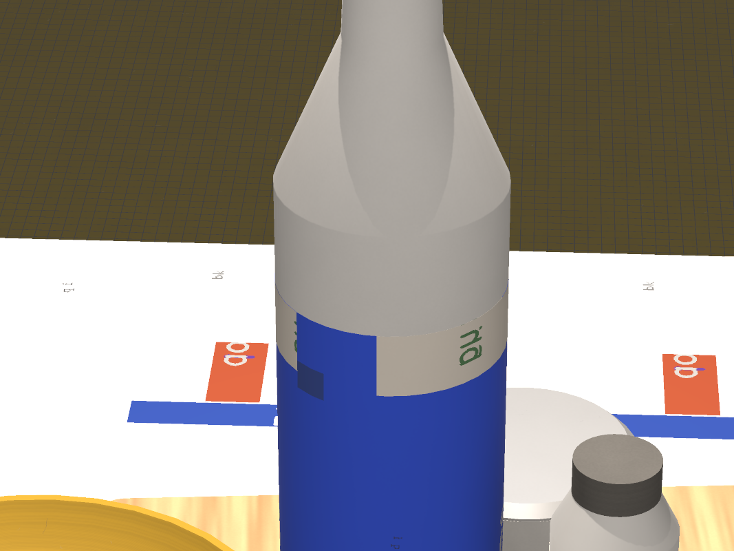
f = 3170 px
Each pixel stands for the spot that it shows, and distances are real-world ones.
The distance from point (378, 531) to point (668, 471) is 20.1 cm.
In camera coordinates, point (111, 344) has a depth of 128.3 cm.
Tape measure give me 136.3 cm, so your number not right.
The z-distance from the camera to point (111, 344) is 136.3 cm.
